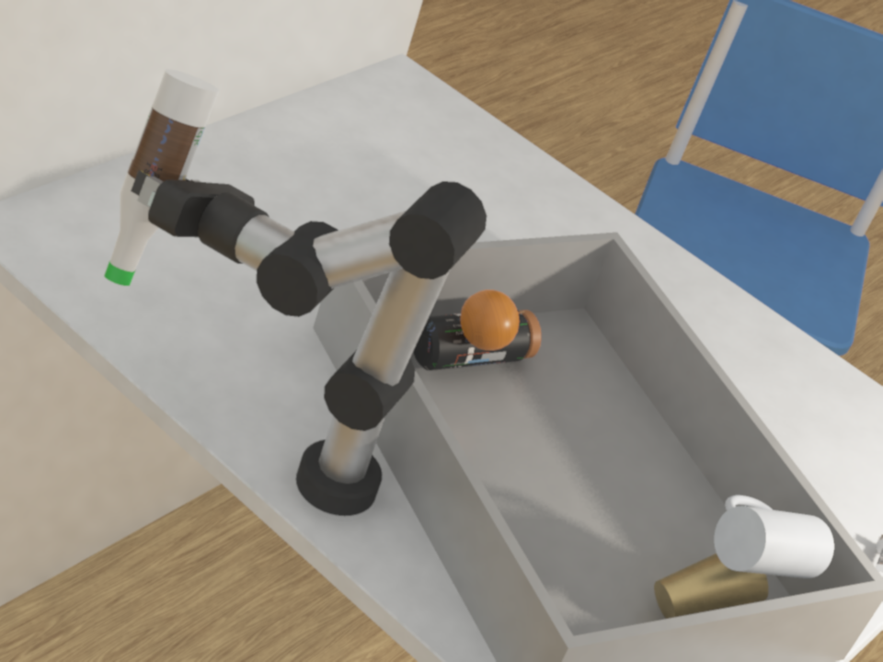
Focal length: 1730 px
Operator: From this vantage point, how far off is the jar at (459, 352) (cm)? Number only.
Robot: 207
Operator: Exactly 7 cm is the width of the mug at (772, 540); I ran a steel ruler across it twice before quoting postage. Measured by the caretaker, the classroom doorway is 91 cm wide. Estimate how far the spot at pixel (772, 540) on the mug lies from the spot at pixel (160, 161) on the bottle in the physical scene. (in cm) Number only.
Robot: 77
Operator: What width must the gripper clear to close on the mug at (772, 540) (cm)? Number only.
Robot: 7
